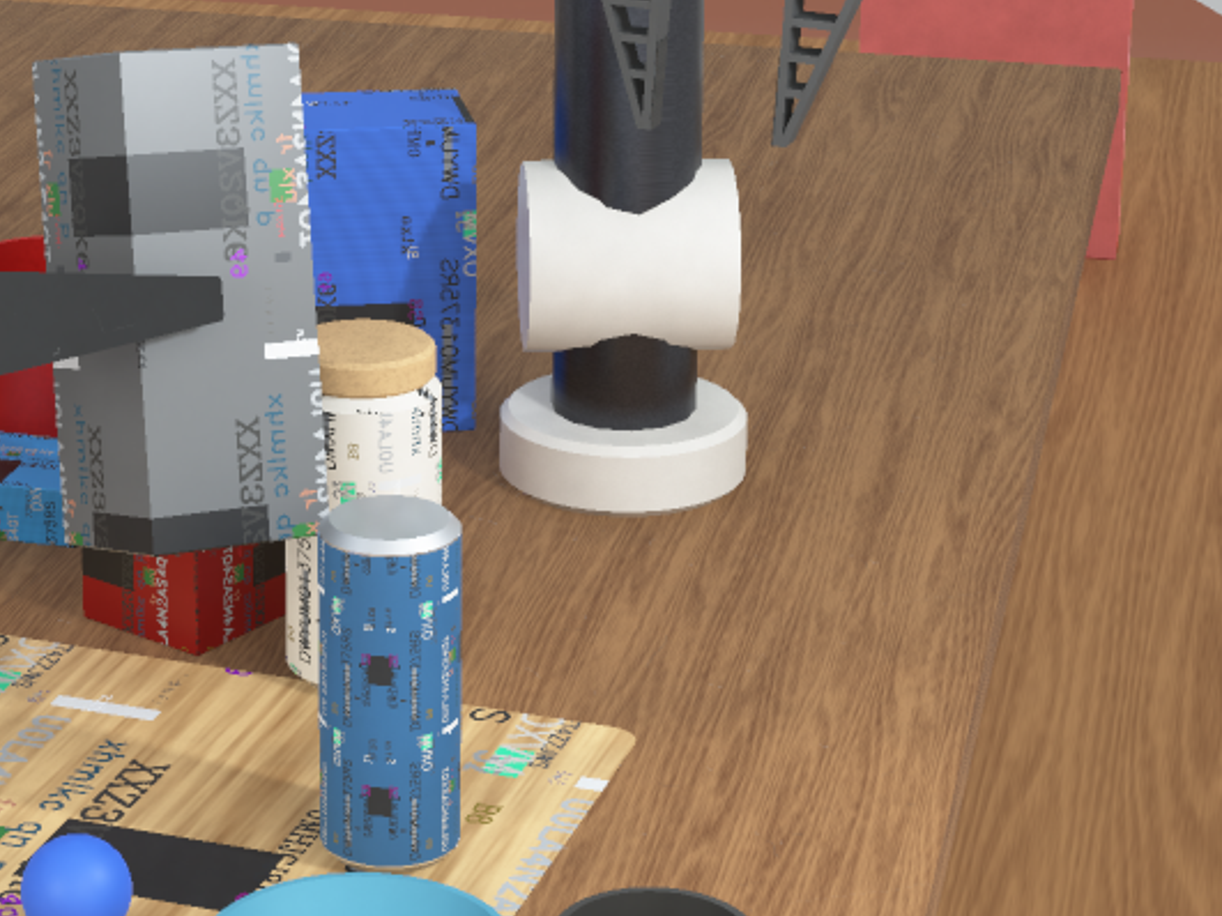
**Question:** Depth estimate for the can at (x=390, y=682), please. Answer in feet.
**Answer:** 4.4 ft.

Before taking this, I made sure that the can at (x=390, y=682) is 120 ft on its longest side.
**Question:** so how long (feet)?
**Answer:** Roughly 0.5 ft. The 120 ft figure must have the wrong number or unit.

